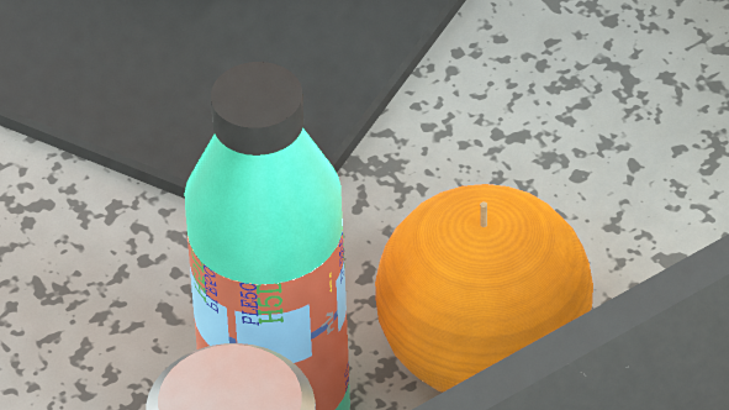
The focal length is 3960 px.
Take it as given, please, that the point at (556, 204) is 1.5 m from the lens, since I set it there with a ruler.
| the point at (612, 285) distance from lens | 1.472 m. |
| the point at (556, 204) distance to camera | 1.5 m. |
